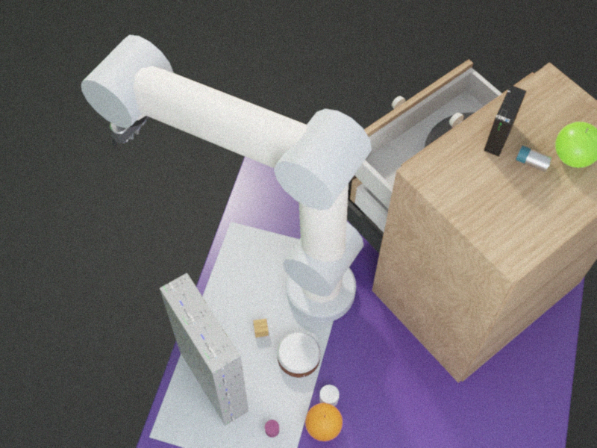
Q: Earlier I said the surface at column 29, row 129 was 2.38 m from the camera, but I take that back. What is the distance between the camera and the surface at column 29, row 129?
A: 2.73 m
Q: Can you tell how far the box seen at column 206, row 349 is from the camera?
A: 1.32 m
